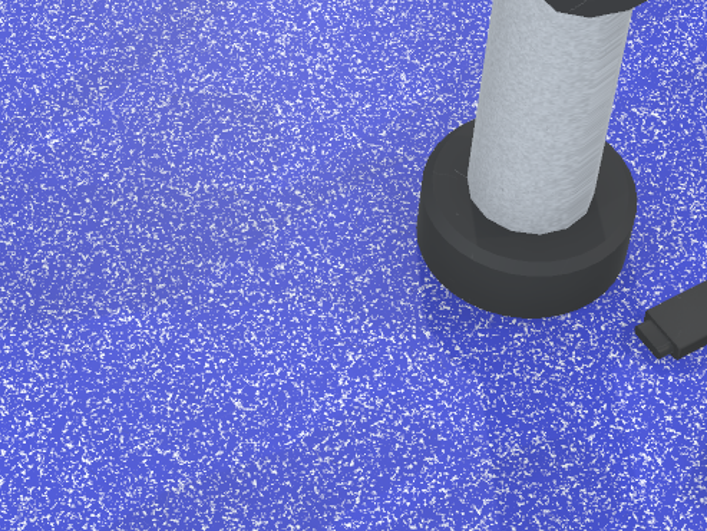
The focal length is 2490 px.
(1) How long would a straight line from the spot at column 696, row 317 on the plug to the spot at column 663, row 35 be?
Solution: 6.4 inches
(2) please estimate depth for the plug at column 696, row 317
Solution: 39.2 inches
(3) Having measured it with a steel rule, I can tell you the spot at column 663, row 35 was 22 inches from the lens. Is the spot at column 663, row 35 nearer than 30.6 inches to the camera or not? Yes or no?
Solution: yes
